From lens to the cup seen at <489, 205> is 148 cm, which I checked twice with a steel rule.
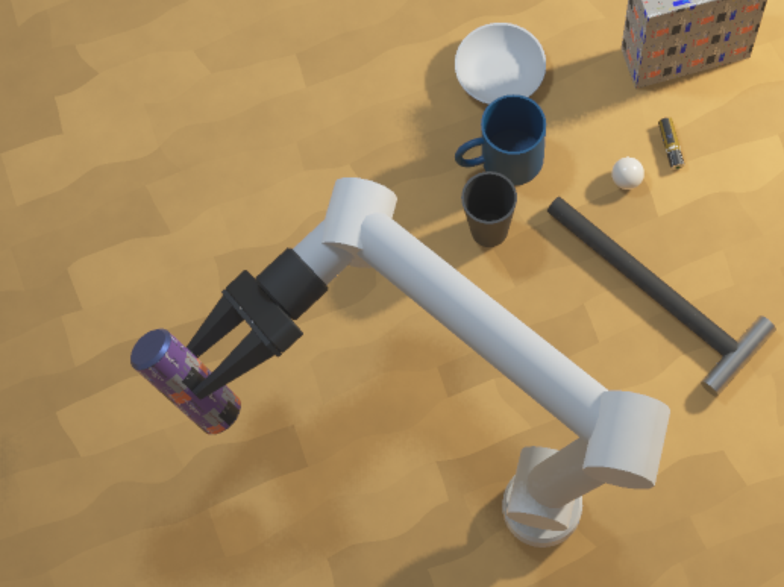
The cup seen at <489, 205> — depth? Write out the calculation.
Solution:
Depth ≈ 148.0 cm (as stated)
No estimate is needed, so the answer is 148.0 cm.
